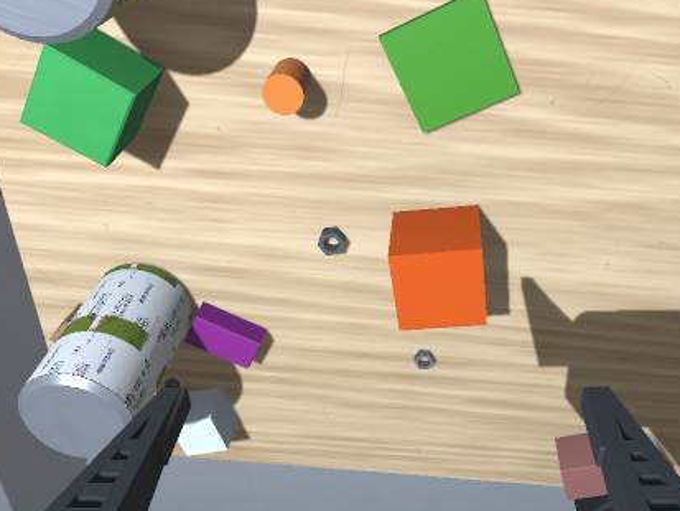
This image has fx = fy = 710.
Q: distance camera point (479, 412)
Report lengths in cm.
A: Looks like 53.4 cm.
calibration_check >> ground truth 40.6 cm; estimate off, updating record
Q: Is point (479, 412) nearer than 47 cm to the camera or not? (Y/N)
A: Y.
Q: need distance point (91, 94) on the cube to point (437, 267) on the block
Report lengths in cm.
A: Straight line: 15.6 cm.
